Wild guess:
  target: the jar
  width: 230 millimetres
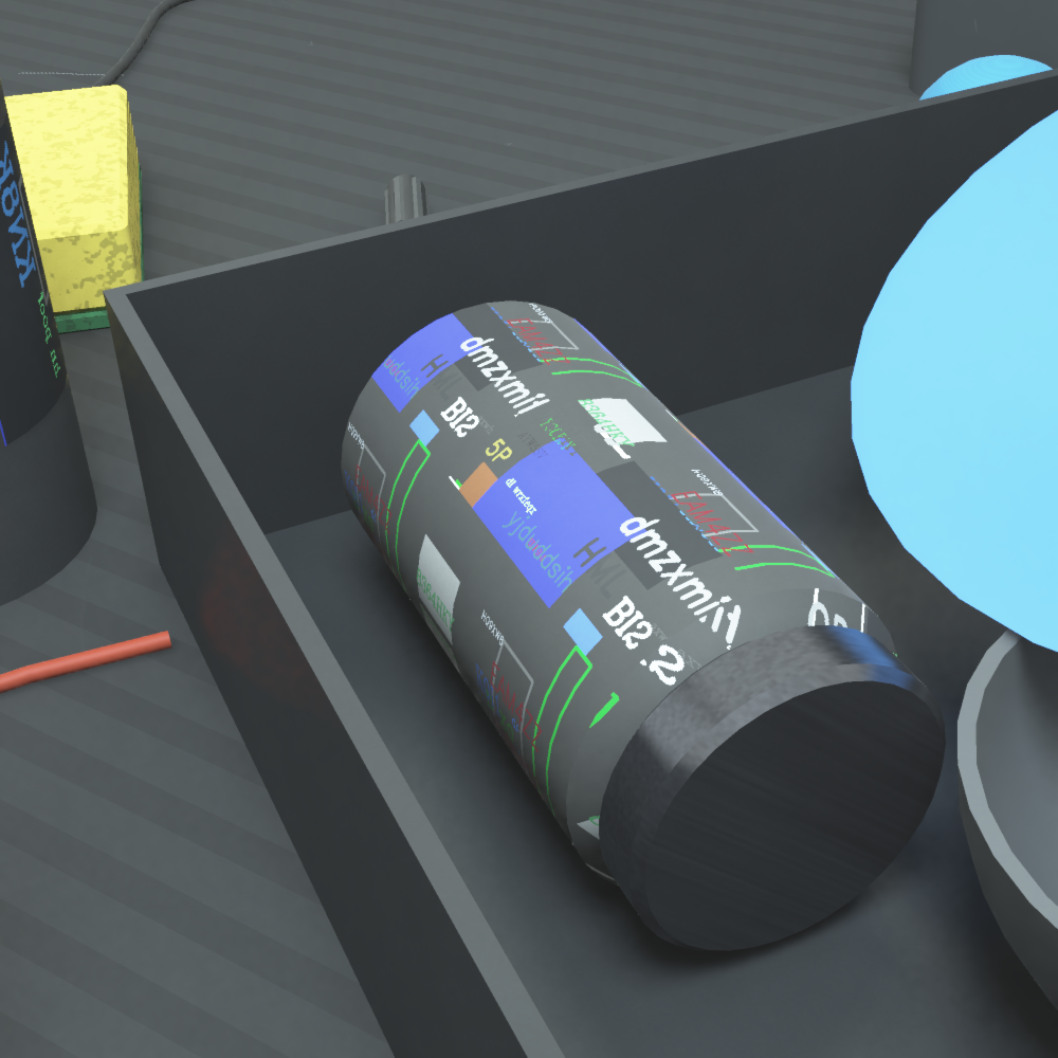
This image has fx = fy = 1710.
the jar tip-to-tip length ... 147 millimetres
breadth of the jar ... 65 millimetres
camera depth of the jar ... 285 millimetres
